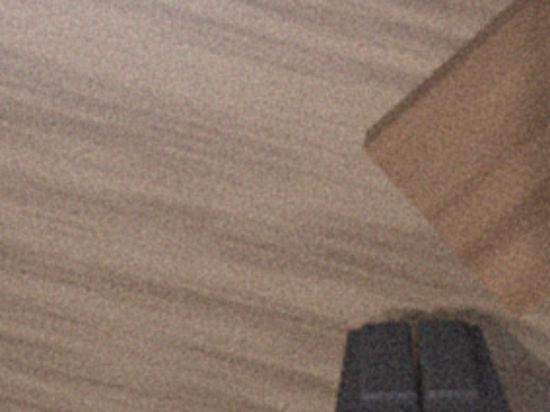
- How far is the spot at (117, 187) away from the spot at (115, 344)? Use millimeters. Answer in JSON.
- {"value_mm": 26}
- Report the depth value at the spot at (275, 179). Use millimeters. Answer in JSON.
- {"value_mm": 102}
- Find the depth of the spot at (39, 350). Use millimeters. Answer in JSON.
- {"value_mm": 116}
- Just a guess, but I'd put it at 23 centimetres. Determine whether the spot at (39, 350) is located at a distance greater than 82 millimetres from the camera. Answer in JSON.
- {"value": true}
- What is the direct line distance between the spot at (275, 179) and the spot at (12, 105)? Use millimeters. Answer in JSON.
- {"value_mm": 42}
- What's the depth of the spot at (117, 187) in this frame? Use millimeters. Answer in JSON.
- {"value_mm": 106}
